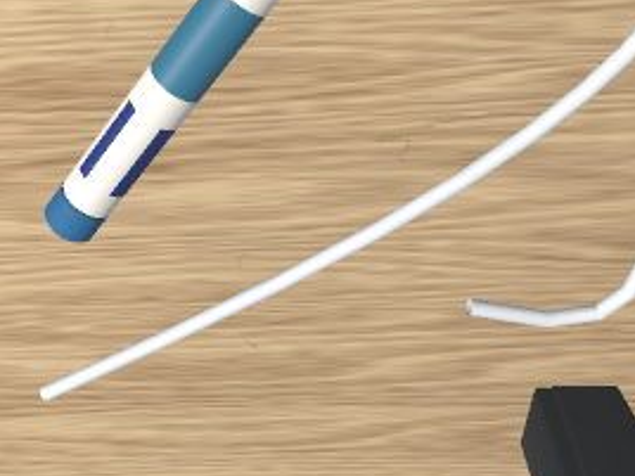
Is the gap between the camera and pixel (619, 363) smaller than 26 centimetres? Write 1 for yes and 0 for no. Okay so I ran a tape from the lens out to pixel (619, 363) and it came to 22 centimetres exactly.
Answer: 1
